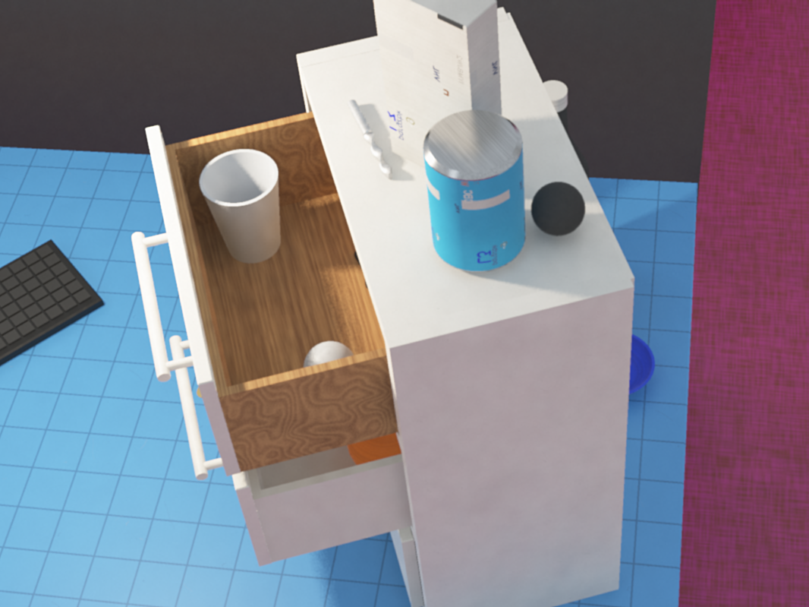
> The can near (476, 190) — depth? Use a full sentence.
The camera sees the can near (476, 190) at a depth of 110.5 cm.
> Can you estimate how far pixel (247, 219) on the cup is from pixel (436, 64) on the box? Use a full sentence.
The 3D distance between pixel (436, 64) on the box and pixel (247, 219) on the cup comes to 27.9 cm.
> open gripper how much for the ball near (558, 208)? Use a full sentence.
Edge to edge, the ball near (558, 208) spans 4.1 cm.
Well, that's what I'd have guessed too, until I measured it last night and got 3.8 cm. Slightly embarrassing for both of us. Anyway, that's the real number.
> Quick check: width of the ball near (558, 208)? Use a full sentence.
Measured across, the ball near (558, 208) comes to 3.8 cm.
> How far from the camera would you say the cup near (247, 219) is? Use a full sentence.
Measured from the camera, the cup near (247, 219) is 124.9 cm away.
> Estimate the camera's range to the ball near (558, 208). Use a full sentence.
The z-distance from the camera to the ball near (558, 208) is 107.9 cm.
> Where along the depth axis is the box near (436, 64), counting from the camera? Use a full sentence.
Seen from the camera, the box near (436, 64) lies at a depth of 106.5 cm.
